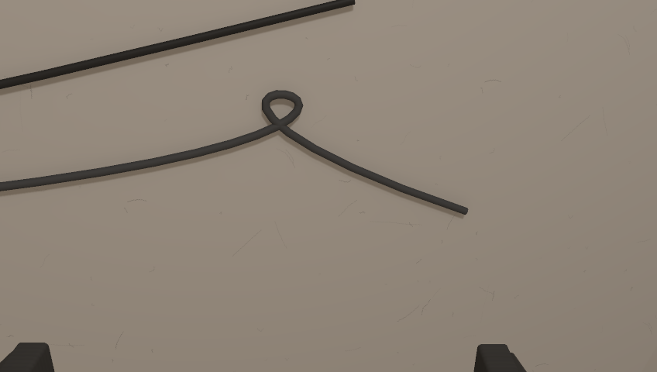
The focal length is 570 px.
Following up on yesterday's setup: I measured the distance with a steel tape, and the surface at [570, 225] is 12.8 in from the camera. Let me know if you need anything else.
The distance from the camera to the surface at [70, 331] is 11.2 in.
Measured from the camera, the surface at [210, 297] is 11.6 in away.
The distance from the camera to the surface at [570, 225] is 12.8 in.
